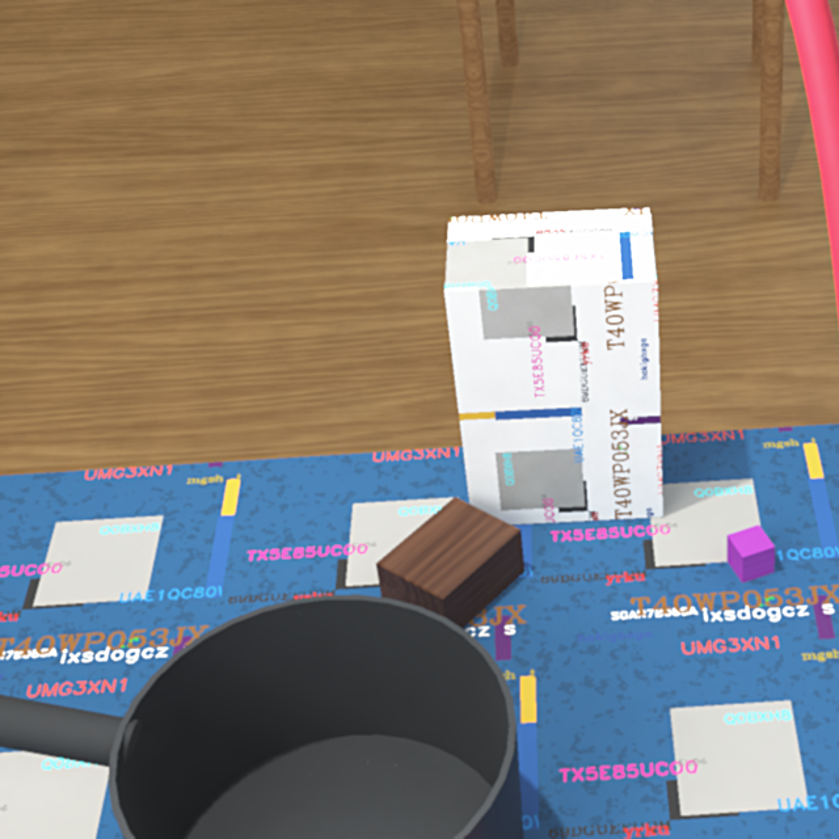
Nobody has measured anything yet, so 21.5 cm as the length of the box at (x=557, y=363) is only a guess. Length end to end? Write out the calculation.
Depth ≈ 95.1 cm
Edge pixels: (547, 214), (562, 520)
Apparent size = sqrt((562 - 547)^2 + (520 - 214)^2) = 306 px
Focal length ≈ 1770 px
Real size = depth * apparent size / focal length = 95.1 * 306 / 1770 = 16.4 cm
